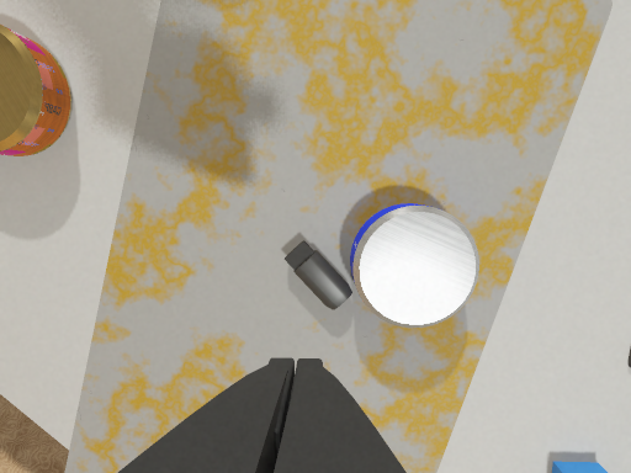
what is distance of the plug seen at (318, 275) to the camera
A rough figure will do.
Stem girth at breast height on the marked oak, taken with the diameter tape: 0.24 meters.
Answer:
0.26 meters.
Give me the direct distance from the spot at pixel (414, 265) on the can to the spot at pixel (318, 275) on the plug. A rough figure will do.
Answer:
0.07 meters.
